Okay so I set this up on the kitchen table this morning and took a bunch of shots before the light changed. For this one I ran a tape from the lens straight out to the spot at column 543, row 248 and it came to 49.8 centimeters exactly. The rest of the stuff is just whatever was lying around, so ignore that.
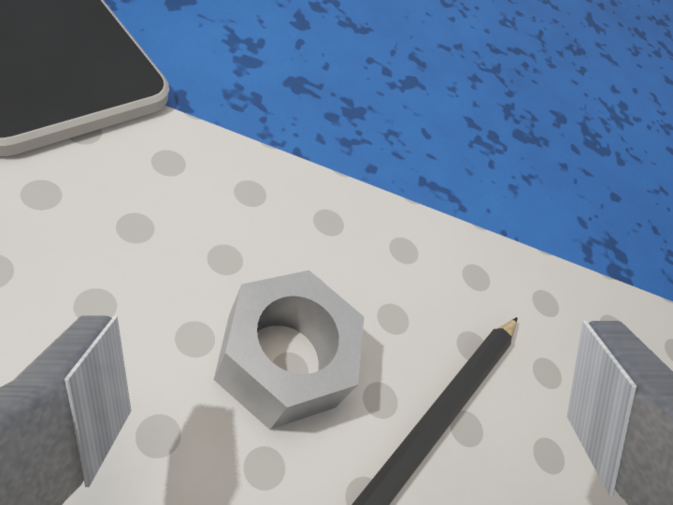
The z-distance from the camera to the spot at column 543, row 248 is 49.8 centimeters.
